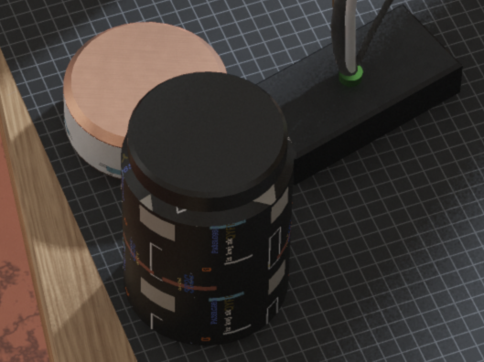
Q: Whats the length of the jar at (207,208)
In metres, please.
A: 0.14 meters
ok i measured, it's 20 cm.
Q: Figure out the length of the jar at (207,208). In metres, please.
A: 0.2 meters
